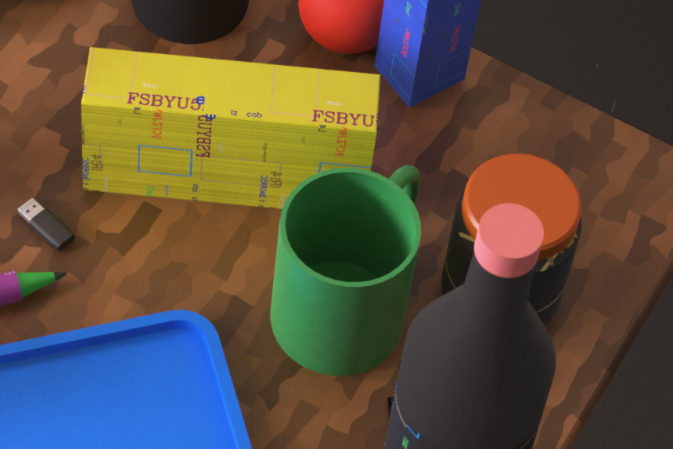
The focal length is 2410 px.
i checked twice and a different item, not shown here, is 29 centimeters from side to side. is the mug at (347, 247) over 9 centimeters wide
No.
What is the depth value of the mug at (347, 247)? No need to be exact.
143 centimeters from the camera.
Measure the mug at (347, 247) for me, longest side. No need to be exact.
It's 12 centimeters long.
